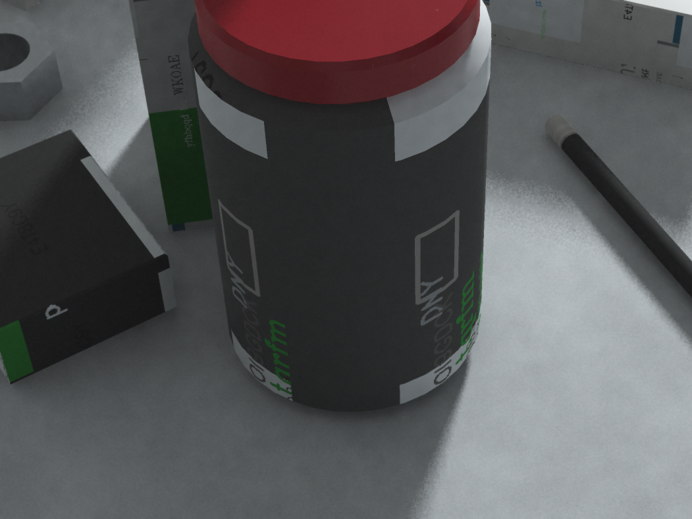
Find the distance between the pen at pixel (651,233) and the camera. 55.9 cm
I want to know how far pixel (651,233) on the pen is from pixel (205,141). 18.4 cm
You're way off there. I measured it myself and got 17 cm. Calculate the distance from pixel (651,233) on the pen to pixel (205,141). 17 cm
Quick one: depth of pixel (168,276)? 49.8 cm
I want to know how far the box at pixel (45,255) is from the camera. 49.3 cm
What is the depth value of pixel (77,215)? 50.6 cm
